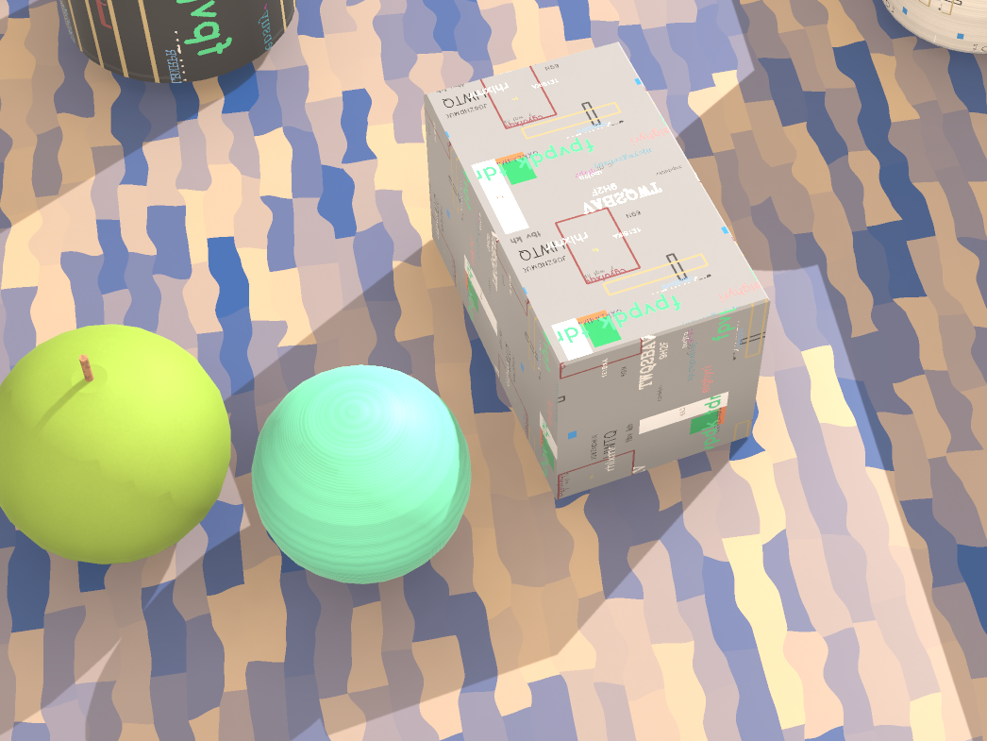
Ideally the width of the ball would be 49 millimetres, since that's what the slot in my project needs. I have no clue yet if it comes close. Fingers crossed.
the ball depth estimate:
583 millimetres
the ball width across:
65 millimetres
